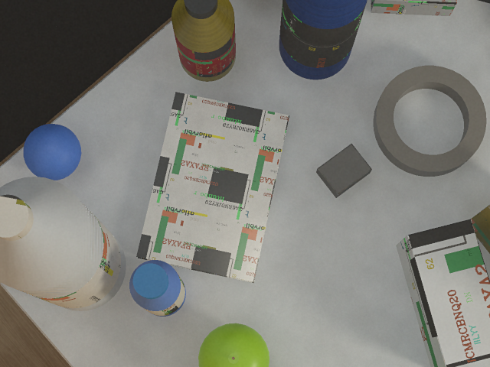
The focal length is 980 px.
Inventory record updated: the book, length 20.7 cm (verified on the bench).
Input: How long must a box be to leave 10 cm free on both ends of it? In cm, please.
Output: 40.7 cm
